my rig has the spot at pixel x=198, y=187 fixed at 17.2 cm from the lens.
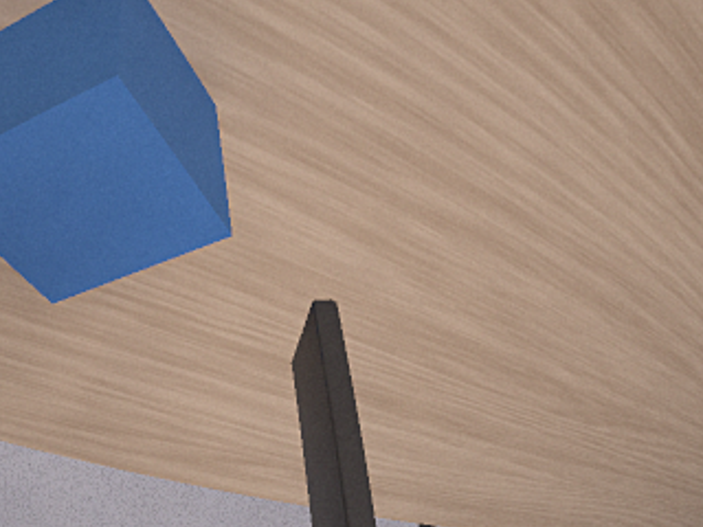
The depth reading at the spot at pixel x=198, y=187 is 17.2 cm.
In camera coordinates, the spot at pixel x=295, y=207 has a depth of 26.8 cm.
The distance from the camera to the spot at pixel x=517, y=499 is 58.4 cm.
